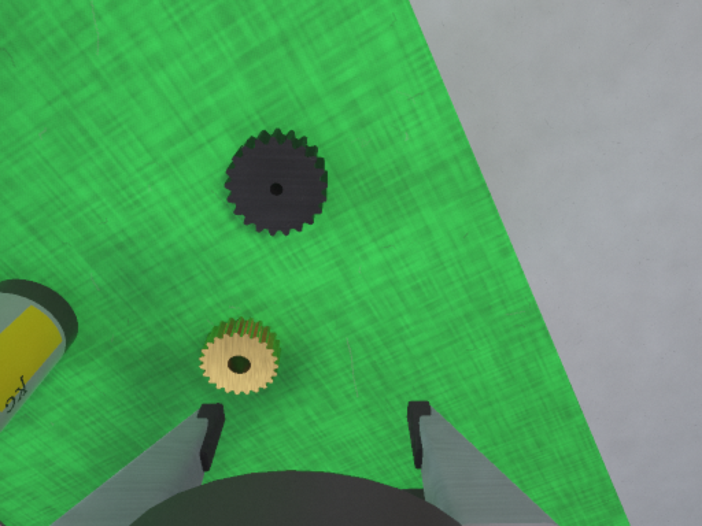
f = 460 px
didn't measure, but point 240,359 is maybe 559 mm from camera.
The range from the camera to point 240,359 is 284 mm.
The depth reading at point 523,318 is 283 mm.
